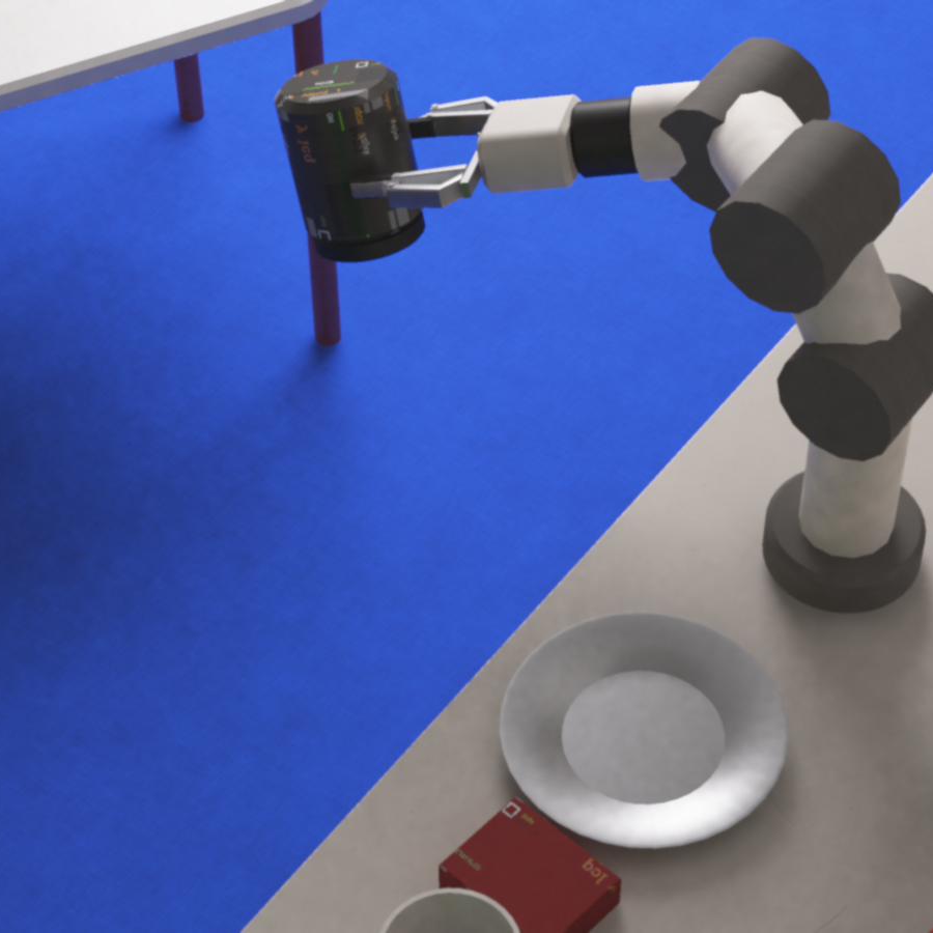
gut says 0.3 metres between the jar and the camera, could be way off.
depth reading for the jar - 1.8 metres
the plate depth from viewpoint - 1.71 metres
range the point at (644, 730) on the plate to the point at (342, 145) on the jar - 0.44 metres
